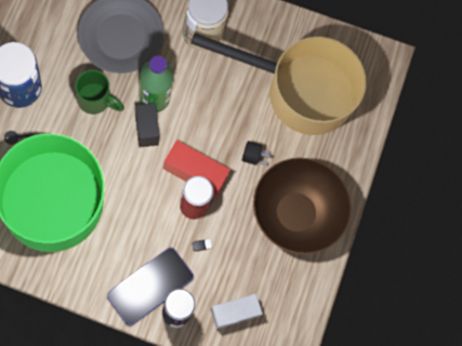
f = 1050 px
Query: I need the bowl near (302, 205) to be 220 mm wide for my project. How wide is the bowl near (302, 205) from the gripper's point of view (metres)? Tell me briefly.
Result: The bowl near (302, 205) measures 0.18 m across.
